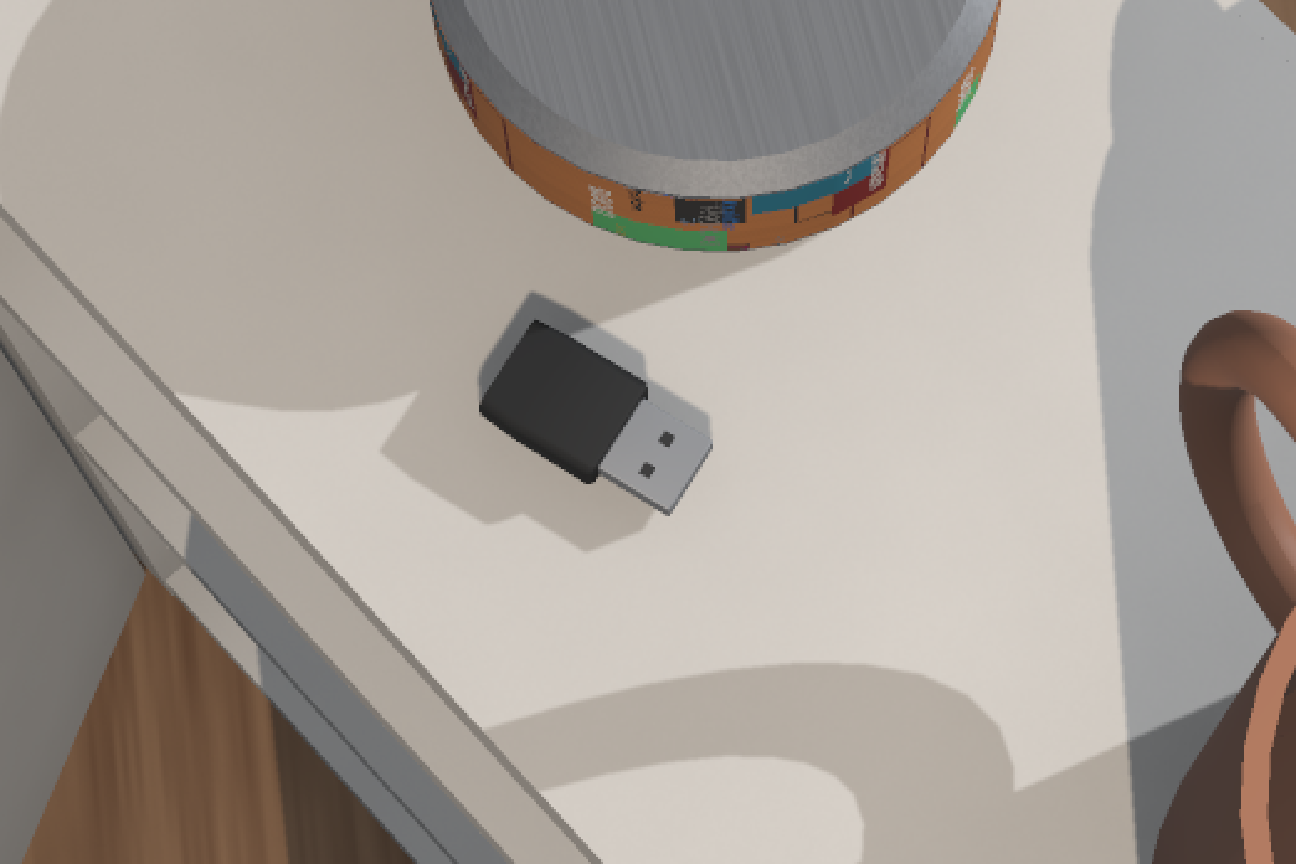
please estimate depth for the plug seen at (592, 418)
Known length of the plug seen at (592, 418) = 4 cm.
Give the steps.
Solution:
Real size = 4.0 cm (your figure)
Edges: (505, 365), (691, 479)
Apparent size = sqrt((691 - 505)^2 + (479 - 365)^2) = 218 px
Focal length: about 4040 px
Distance = focal length * real size / apparent size = 4040 * 4.0 / 218 = 74.1 cm
